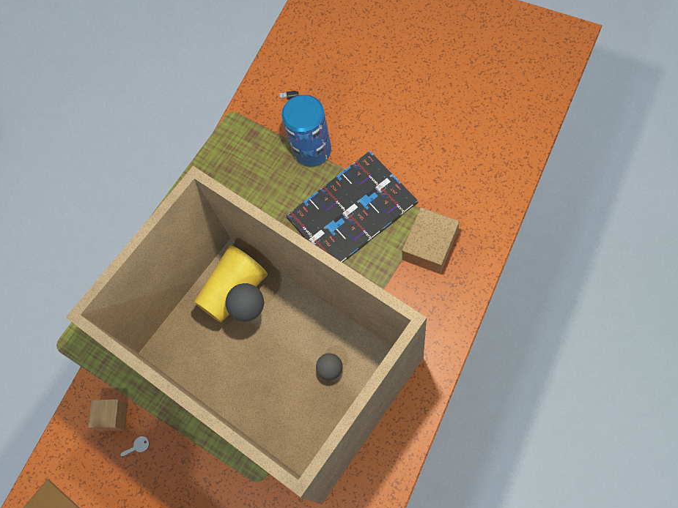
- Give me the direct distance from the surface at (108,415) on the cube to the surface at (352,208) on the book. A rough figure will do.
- 19 in
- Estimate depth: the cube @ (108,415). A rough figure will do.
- 43 in
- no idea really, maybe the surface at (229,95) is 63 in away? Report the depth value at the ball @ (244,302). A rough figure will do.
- 42 in
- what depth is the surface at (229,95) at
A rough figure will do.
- 93 in
